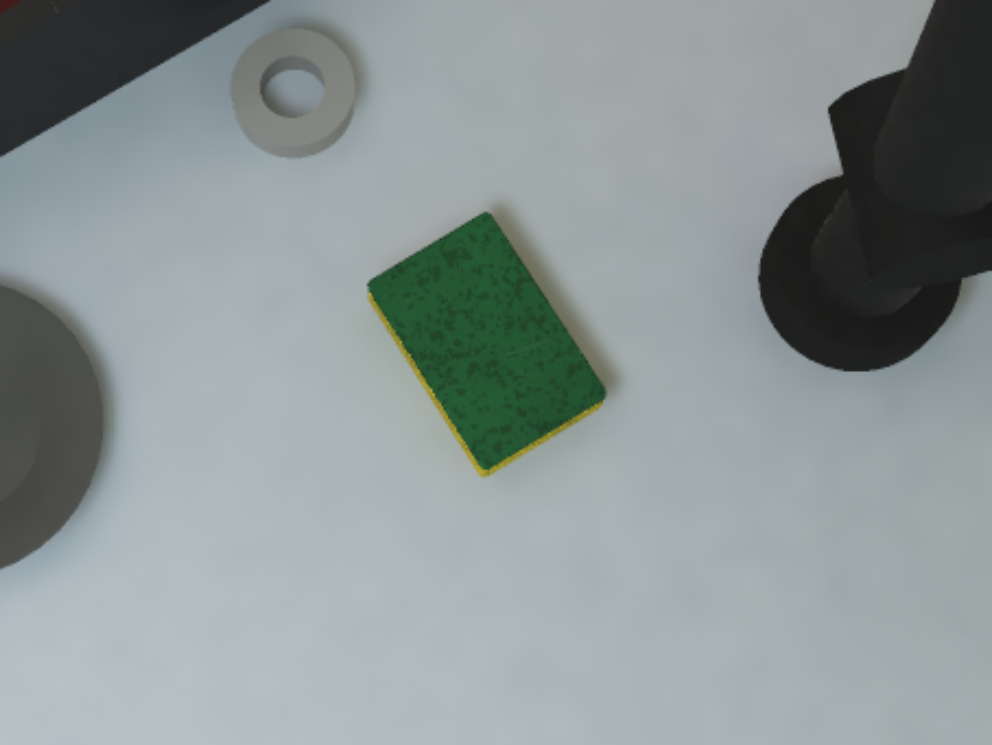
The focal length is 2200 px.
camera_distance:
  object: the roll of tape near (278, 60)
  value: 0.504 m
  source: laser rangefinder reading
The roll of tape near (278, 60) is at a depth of 0.504 m.
